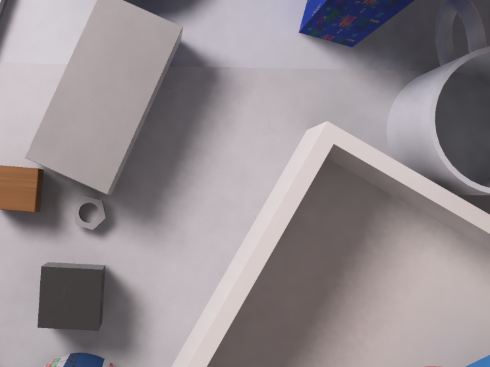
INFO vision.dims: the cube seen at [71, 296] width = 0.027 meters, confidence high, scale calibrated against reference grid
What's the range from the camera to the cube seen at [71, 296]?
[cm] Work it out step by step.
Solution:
Actual span: about 2.7 cm (from the question)
Edge pixels: (40, 294), (103, 298)
Span in pixels = sqrt((103 - 40)^2 + (298 - 294)^2) = 63 px
Focal length: about 970 px
Depth = focal length * actual span / span in pixels = 970 * 2.7 / 63 = 41.6 cm
